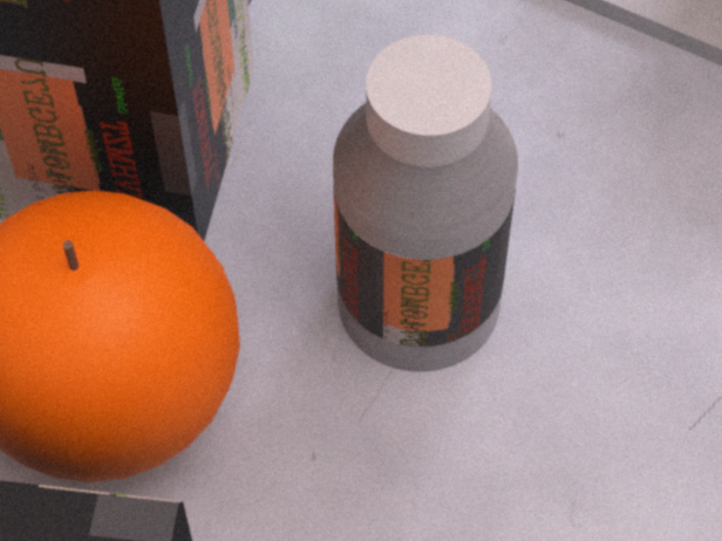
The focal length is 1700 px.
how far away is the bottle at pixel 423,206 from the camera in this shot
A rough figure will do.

Approx. 16 inches

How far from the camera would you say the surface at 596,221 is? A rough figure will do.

Approx. 20 inches

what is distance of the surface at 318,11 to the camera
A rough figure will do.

Approx. 22 inches

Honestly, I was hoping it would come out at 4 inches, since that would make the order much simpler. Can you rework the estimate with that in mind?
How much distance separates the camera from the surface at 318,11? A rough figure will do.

Approx. 22 inches

